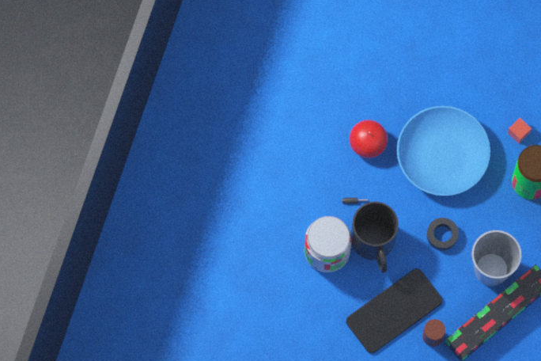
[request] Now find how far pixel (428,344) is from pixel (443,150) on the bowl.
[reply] It comes to 1.1 feet.
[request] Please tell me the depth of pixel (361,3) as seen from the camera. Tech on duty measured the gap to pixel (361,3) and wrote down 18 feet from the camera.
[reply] You said it's 18 feet.
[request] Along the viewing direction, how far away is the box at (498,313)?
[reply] The camera is 17.4 feet from the box at (498,313).
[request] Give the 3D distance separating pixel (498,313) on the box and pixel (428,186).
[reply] 0.8 feet
